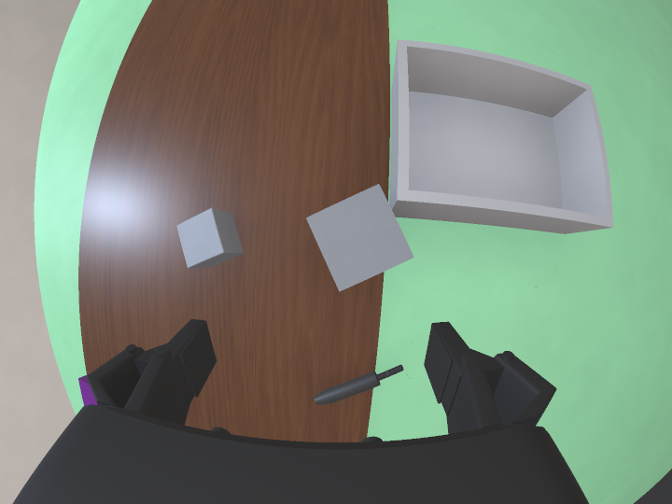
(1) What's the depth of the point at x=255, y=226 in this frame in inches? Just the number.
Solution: 5.8
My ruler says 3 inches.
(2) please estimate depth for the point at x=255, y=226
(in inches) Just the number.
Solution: 3
